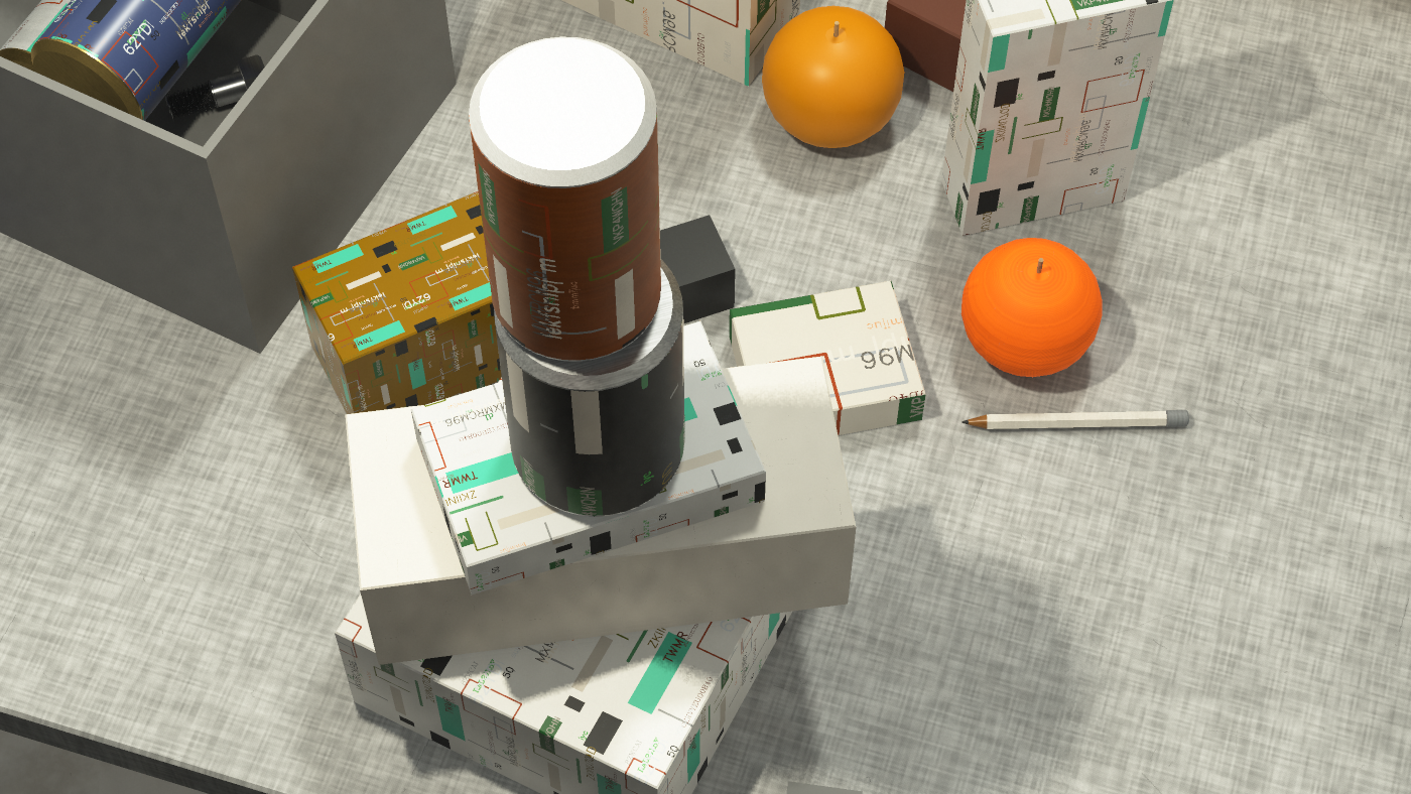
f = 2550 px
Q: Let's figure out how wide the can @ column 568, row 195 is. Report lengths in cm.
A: 6.4 cm.
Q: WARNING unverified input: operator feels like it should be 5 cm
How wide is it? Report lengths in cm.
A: 6.4 cm.
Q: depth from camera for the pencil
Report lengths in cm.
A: 129.5 cm.
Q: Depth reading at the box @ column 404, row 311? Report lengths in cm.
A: 124.8 cm.
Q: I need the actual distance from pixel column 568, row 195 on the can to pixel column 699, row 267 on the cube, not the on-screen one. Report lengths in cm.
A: 42.8 cm.
